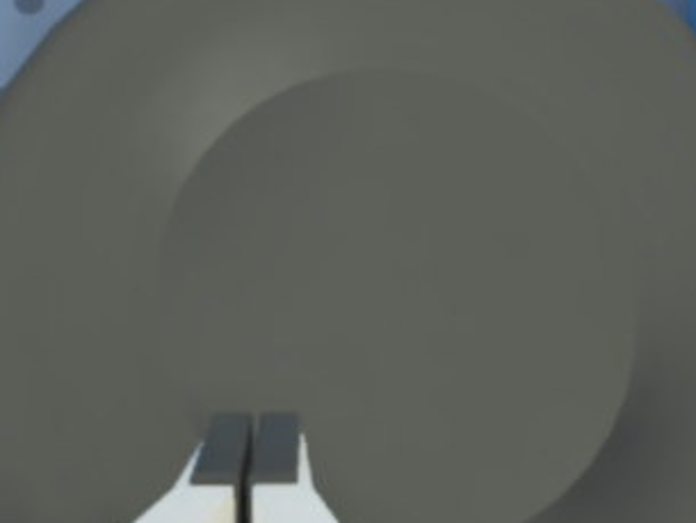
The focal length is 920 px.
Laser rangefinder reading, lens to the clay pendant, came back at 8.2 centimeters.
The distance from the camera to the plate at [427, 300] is 22 centimeters.
